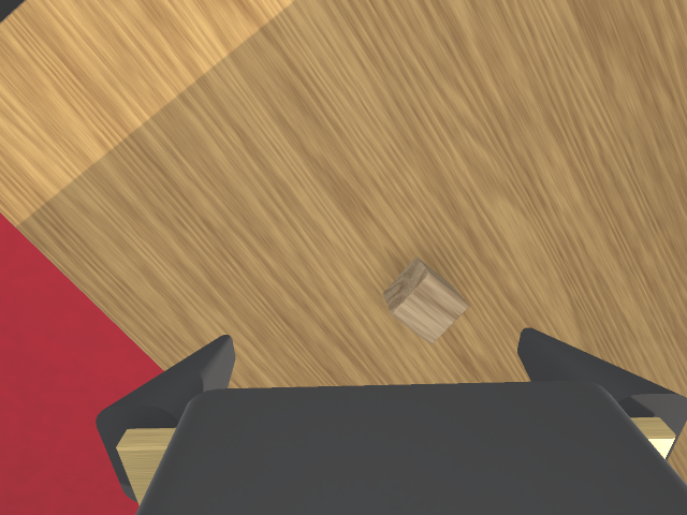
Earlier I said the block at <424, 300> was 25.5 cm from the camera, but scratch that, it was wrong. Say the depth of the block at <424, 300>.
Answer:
30.7 cm
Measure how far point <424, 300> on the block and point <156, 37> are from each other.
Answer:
28.2 cm
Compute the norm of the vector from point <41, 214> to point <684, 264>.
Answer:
57.3 cm
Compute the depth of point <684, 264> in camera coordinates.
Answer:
36.3 cm
